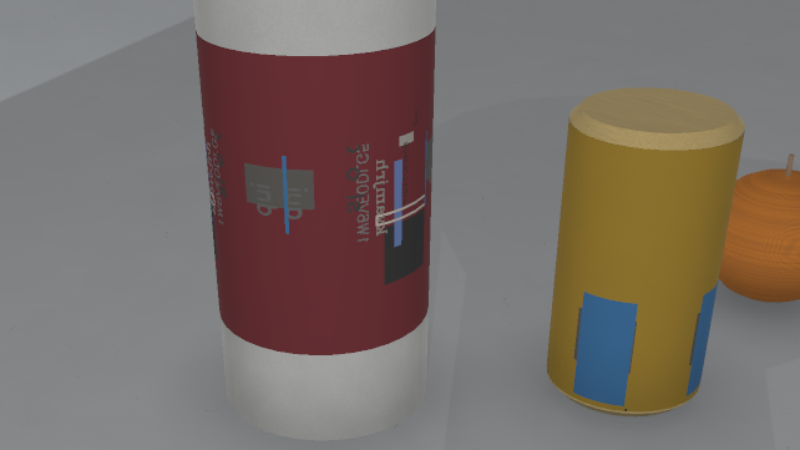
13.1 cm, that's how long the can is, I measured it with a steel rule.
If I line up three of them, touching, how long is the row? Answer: 39.3 cm.
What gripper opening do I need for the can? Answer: 6.3 cm.
